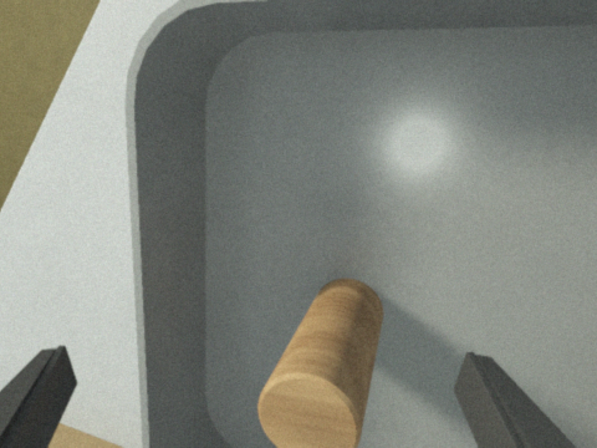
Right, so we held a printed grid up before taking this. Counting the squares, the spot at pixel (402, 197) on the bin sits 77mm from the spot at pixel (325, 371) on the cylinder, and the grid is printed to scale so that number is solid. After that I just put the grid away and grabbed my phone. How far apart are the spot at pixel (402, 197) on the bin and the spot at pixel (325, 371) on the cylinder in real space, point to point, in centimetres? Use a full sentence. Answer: A straight line from the spot at pixel (402, 197) on the bin to the spot at pixel (325, 371) on the cylinder would be 7.7 cm long.
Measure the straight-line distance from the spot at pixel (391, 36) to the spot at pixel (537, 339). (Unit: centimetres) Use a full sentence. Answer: The Euclidean distance from the spot at pixel (391, 36) to the spot at pixel (537, 339) measures 12.1 cm.
